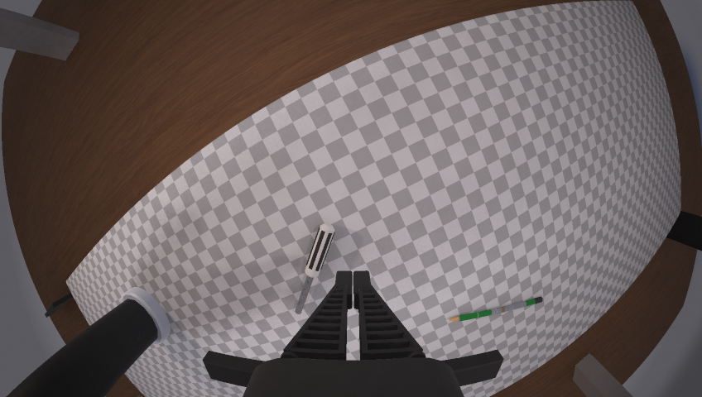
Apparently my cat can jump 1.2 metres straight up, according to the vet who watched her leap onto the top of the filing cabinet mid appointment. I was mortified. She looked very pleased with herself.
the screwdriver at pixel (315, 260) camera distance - 0.22 metres
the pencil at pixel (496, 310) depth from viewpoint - 0.237 metres
